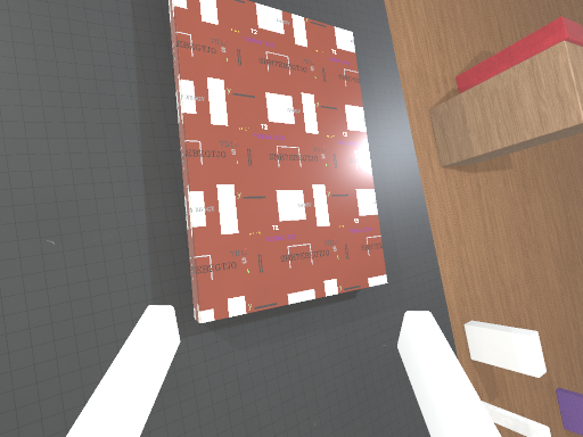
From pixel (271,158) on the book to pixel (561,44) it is 156.2cm.
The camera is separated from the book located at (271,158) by 23.9cm.
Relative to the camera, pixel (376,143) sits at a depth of 32.3cm.
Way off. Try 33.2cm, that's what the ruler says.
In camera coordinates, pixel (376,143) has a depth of 33.2cm.
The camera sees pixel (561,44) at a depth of 122.3cm.
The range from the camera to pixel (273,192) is 24.3cm.
